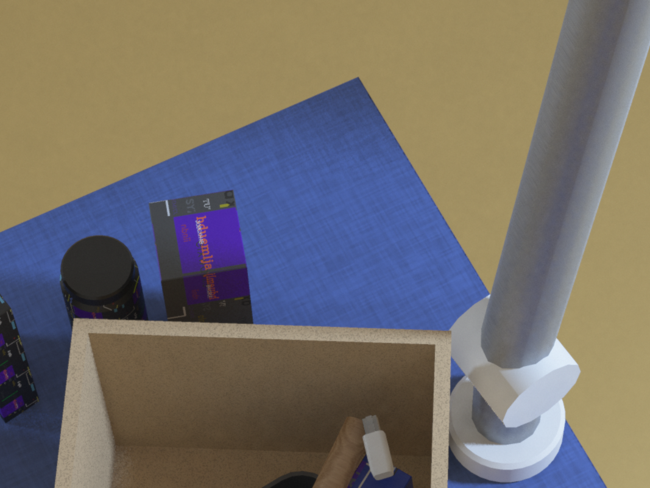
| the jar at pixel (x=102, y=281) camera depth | 6.6ft |
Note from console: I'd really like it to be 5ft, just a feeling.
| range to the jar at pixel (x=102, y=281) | 6.6ft |
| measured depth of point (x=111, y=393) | 6.5ft |
